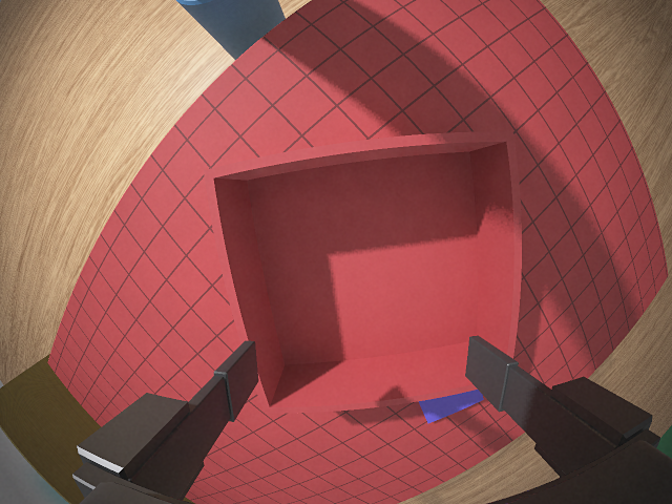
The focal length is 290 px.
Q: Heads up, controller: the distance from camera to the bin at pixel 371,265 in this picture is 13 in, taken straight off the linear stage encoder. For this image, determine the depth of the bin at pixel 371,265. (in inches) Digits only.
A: 13
